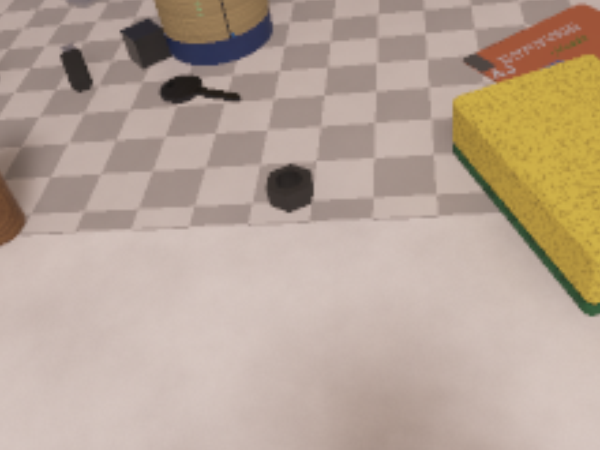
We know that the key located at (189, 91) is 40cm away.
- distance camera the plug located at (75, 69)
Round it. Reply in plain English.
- 42cm from the camera.
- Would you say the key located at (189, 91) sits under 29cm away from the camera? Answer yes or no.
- no
